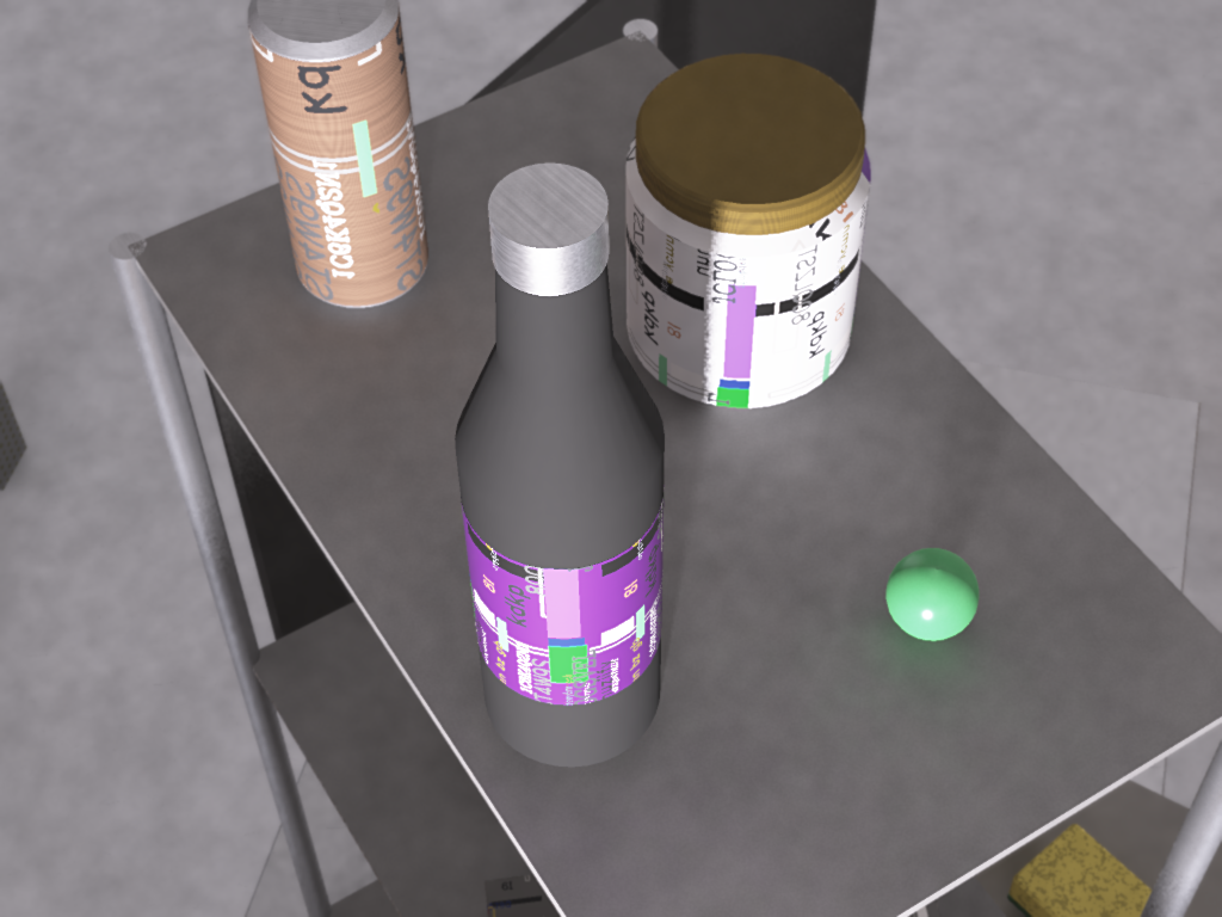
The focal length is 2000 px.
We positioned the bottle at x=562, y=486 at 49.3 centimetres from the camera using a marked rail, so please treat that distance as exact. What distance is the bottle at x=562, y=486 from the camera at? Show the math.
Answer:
Distance ≈ 49.3 cm (as stated)
No estimate is needed, so the answer is 49.3 cm.
